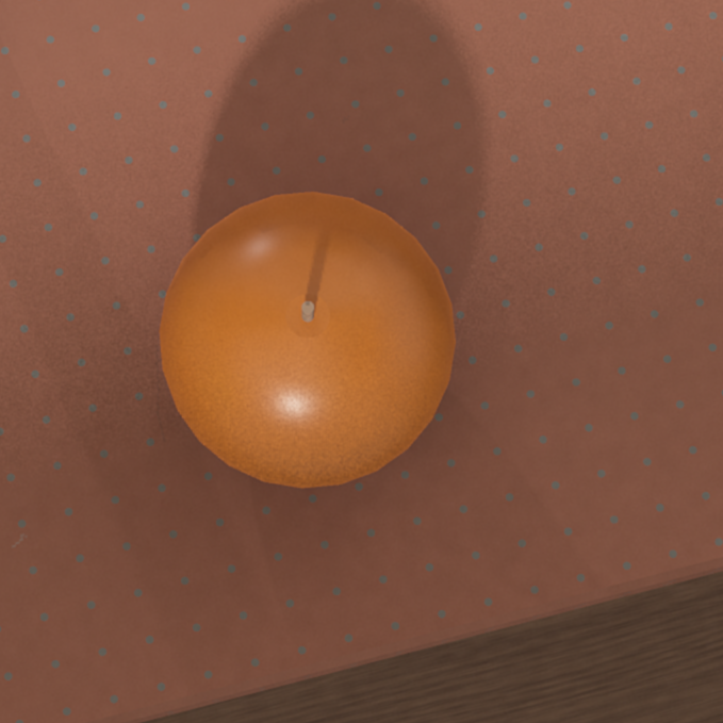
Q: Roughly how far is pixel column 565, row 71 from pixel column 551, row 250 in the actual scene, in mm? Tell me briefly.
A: approx 42 millimetres
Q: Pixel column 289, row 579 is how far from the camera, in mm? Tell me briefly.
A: Depth: 599 millimetres.
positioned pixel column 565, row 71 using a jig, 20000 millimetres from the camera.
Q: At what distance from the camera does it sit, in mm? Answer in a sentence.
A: It looks closer to 619 millimetres, so I'd double-check that 20000 millimetres.
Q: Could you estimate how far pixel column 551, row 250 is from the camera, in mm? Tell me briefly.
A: Somewhere near 612 millimetres.
